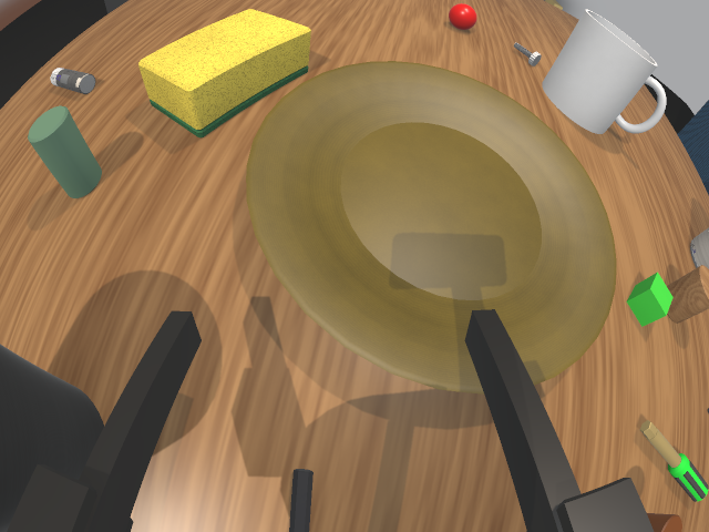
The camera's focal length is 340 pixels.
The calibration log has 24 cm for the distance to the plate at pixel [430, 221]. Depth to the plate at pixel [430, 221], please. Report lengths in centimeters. 24 centimeters
